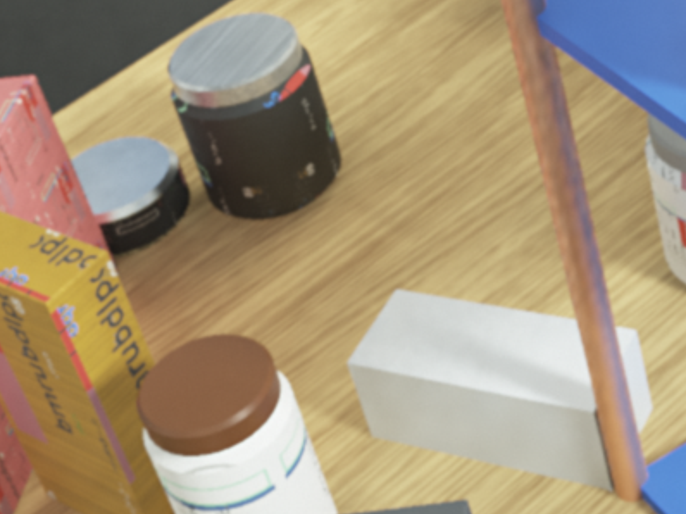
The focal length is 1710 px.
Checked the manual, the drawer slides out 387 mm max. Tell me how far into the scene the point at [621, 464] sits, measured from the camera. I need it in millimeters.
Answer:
786 mm
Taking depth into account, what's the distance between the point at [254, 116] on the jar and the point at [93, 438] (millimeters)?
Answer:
250 mm
